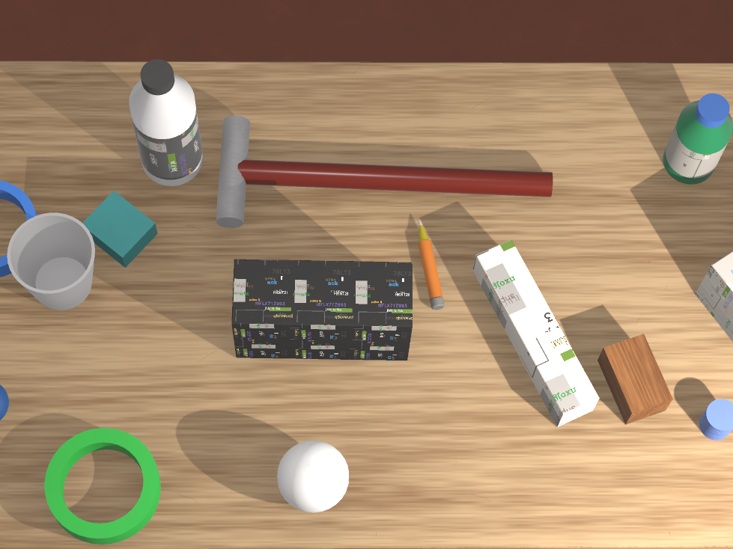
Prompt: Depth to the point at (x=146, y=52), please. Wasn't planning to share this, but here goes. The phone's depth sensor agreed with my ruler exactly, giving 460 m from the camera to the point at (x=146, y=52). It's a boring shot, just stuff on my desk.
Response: Roughly 2.47 m. The 460 m figure must have the wrong number or unit.

